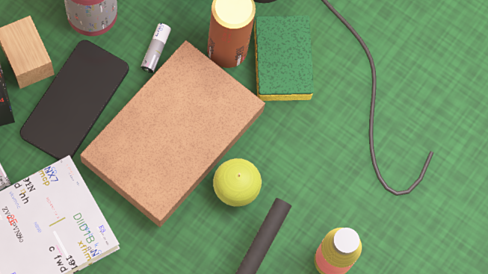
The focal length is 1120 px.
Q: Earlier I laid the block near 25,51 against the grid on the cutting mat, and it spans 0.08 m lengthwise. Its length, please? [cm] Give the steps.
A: Actual span = 8.0 cm (as stated)
No estimate is needed, so the answer is 8.0 cm.
